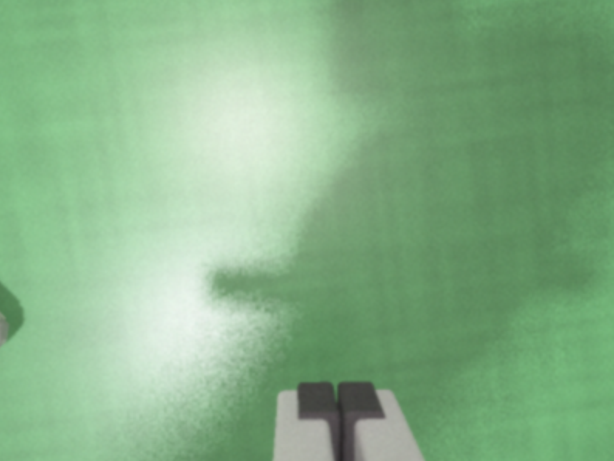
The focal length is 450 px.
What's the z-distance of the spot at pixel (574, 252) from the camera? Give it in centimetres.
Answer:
14
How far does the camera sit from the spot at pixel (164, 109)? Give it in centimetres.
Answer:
13.1
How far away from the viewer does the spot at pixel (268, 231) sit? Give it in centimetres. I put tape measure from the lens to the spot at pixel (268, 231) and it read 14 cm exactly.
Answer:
14
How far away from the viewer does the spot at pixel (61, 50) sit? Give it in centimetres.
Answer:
13.3
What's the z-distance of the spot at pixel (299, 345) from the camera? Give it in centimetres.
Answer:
14.3
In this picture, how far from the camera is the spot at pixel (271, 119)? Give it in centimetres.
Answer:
13.7
